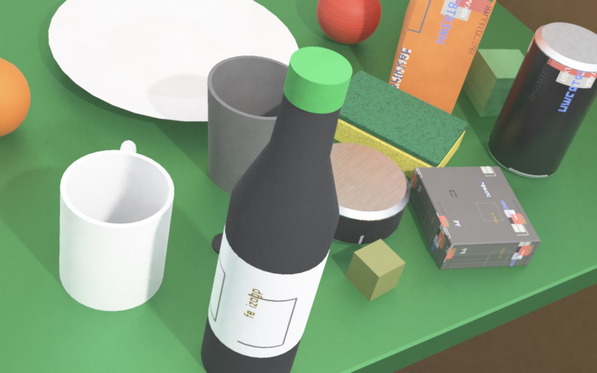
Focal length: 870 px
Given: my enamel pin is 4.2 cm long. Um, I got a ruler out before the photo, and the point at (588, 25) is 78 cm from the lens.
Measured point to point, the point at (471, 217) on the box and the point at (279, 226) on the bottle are 18.6 cm apart.
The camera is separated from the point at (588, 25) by 78 cm.
